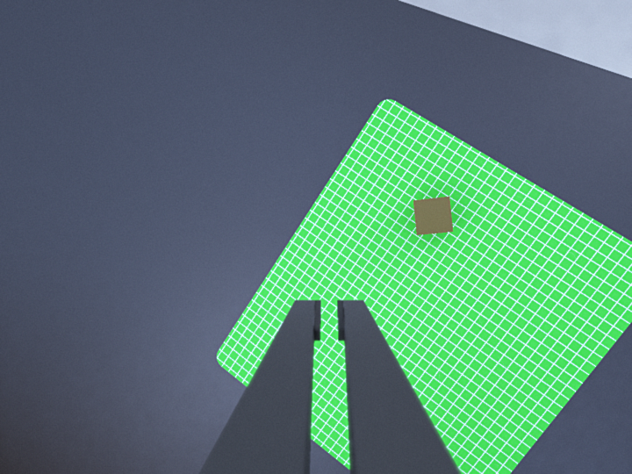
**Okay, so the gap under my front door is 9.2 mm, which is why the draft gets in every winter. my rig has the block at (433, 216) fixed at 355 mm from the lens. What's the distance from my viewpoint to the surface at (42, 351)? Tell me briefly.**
Relative to the camera, the surface at (42, 351) sits at a depth of 481 mm.

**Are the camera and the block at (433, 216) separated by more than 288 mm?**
yes

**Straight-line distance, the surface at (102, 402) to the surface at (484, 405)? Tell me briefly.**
Going straight from the surface at (102, 402) to the surface at (484, 405) covers 392 mm.

